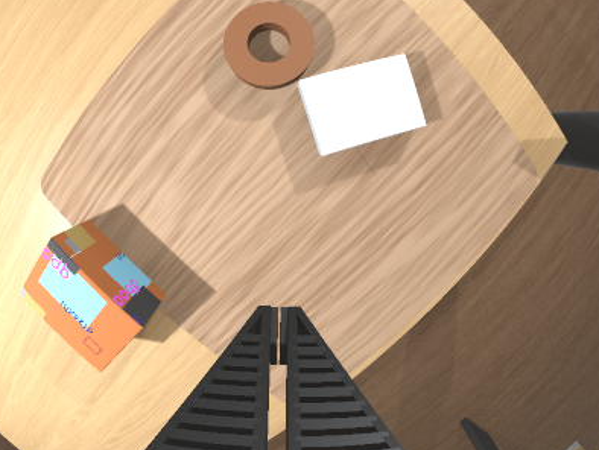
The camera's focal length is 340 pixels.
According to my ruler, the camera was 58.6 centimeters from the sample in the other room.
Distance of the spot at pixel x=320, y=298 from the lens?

Estimated at 29.6 centimeters.

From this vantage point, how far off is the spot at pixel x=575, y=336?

It's 121.4 centimeters away.

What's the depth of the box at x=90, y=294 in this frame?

Approximately 21.9 centimeters.

